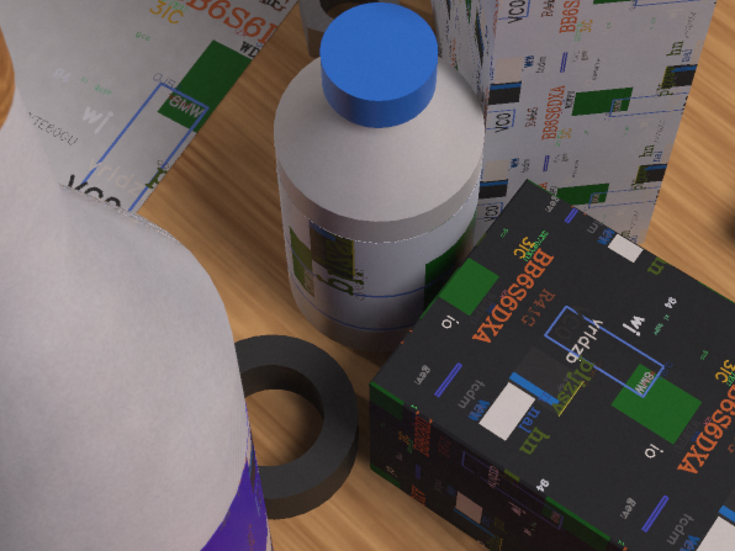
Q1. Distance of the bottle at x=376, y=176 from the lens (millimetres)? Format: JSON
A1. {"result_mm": 442}

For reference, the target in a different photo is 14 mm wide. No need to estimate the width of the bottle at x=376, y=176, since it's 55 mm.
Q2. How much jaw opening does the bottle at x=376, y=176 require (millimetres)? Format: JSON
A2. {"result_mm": 55}

